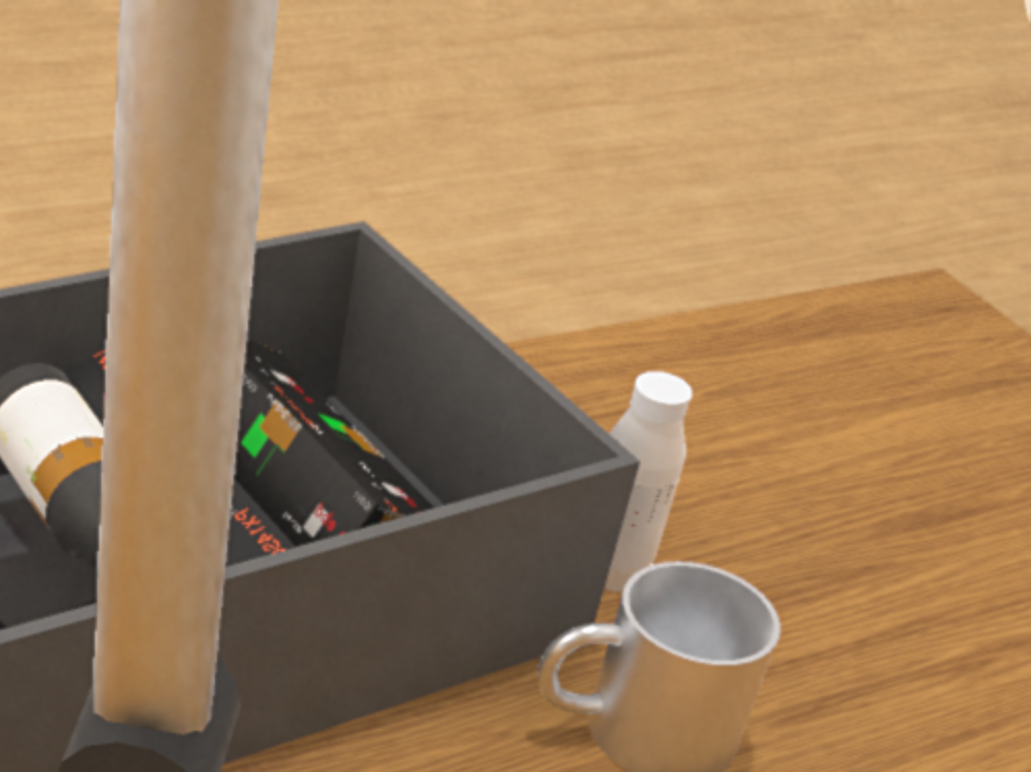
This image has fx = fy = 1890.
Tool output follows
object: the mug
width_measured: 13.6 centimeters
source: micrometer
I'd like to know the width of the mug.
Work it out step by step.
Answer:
True size = 13.6 cm (as stated)
So the width is 13.6 cm.
